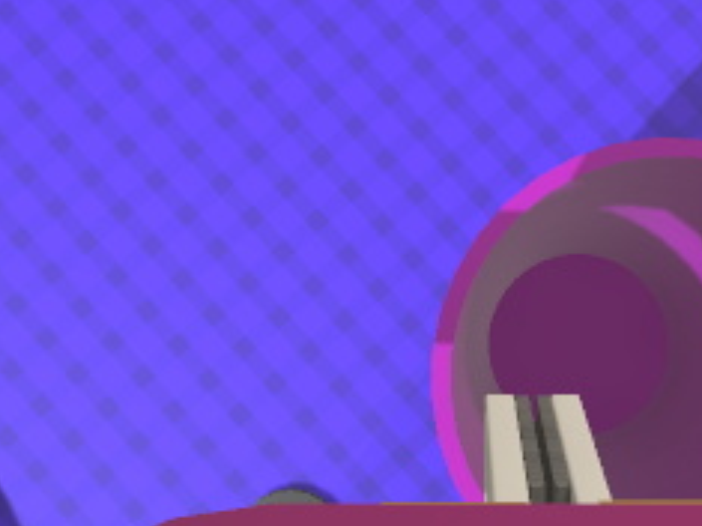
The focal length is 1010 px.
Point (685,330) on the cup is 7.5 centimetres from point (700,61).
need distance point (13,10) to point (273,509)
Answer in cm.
23.7
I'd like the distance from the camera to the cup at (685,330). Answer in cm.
24.7
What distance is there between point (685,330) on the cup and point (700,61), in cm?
7.5
